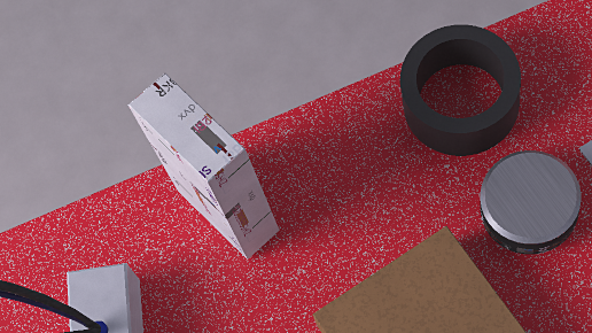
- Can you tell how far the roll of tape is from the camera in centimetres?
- 116.9 cm.
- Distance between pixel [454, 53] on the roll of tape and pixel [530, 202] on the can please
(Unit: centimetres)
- 16.2 cm.
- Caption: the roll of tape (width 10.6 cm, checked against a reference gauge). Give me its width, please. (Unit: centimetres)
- 10.6 cm.
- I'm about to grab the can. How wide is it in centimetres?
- 8.6 cm.
